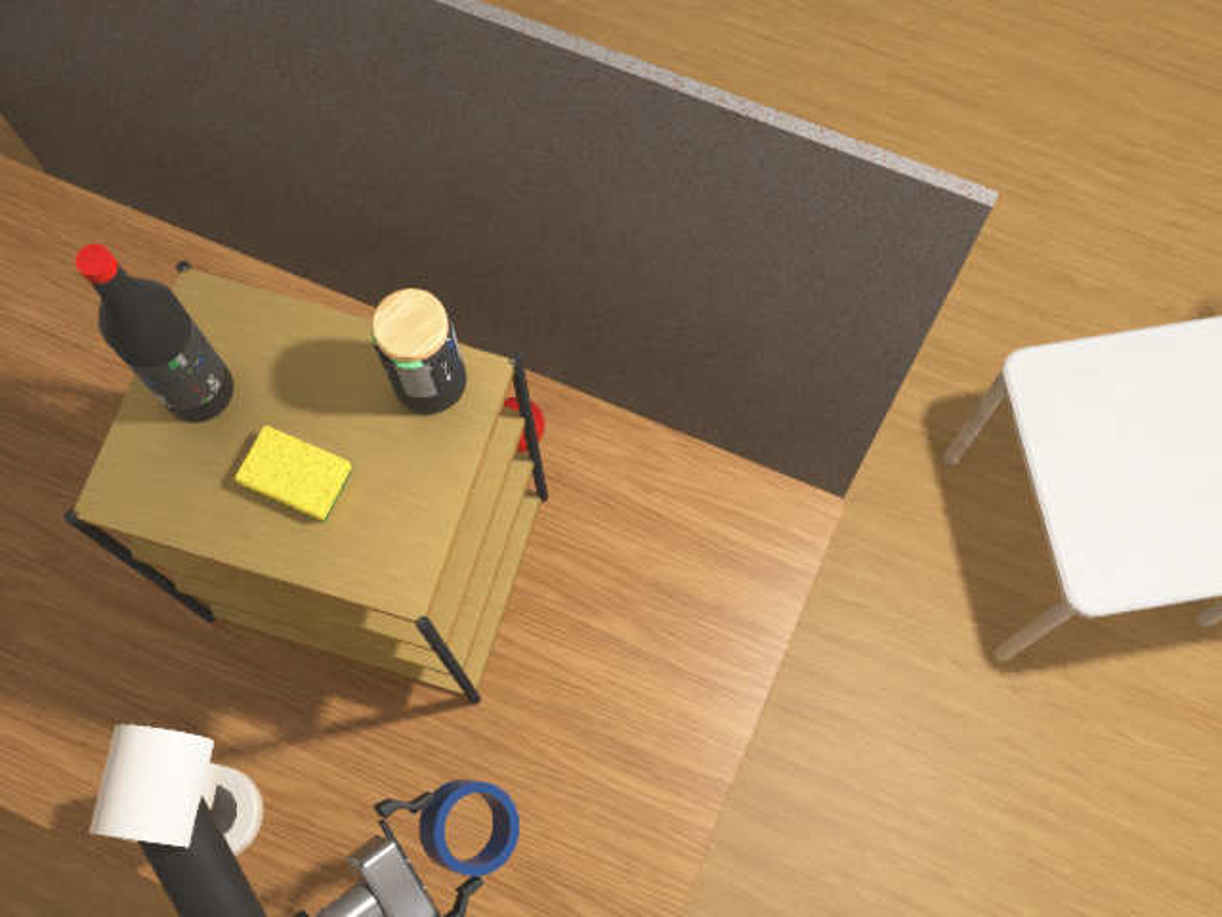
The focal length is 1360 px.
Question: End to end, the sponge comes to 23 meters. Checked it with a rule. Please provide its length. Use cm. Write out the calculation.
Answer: 23 meters can't be right, so I'll go by the picture.
Depth ~ 139.0 cm
Edge pixels: (248, 453), (339, 493)
Apparent size = sqrt((339 - 248)**2 + (493 - 453)**2) = 99 px
Real size = depth * apparent size / focal length = 139.0 * 99 / 1360 = 10.1 cm
